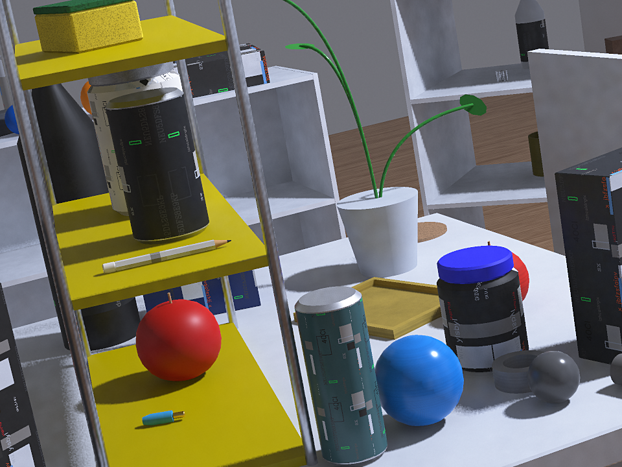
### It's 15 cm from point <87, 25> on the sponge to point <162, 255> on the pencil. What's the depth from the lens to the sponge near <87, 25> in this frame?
Depth: 80.6 cm.

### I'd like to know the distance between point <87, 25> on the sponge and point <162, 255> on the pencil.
Straight line: 15 cm.

